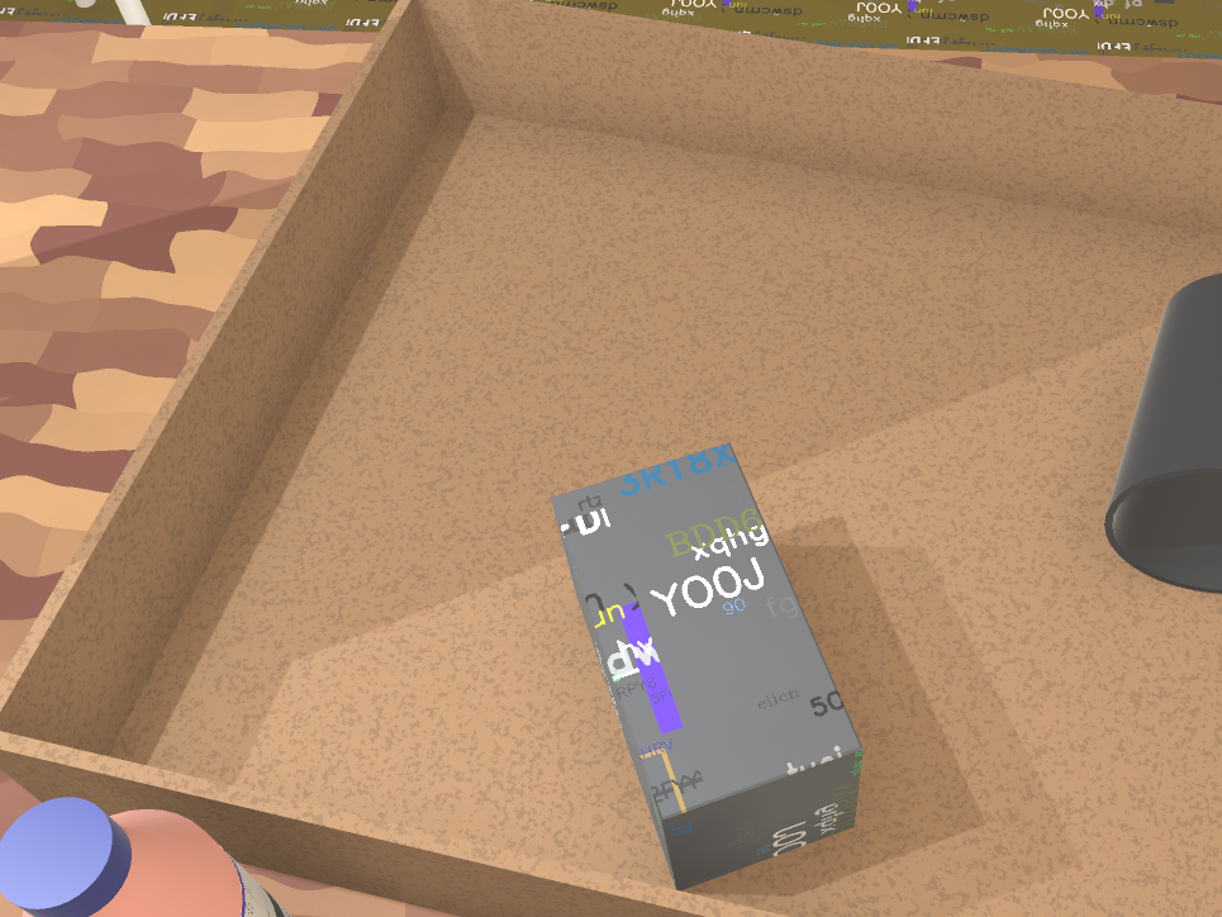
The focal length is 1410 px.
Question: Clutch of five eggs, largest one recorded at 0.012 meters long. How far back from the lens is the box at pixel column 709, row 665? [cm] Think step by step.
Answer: Real size ≈ 14.7 cm
Opposite edges: (650, 467), (781, 853)
Apparent size = √((781 - 650)² + (853 - 467)²) = 408 px
Depth = focal length × real size / apparent size = 1410 × 14.7 / 408 = 50.8 cm
